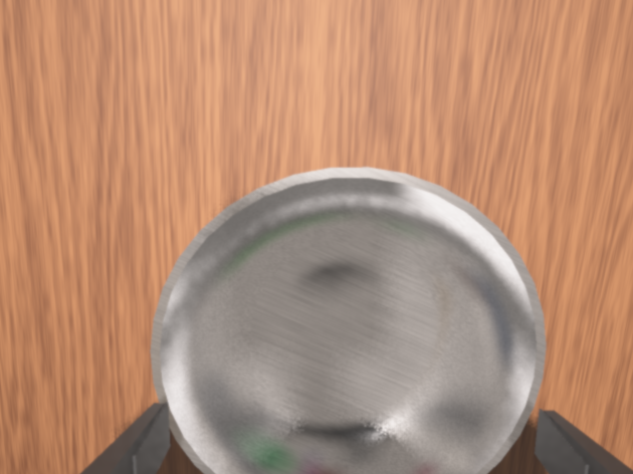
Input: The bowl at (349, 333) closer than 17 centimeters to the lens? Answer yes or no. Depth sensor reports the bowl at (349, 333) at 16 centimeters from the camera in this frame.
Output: yes
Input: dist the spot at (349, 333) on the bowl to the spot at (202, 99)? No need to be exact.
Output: roughly 8 centimeters
